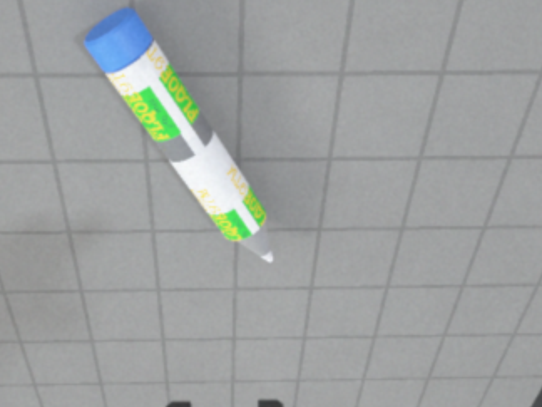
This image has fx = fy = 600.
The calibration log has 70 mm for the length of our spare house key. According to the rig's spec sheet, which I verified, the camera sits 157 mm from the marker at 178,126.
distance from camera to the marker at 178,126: 157 mm
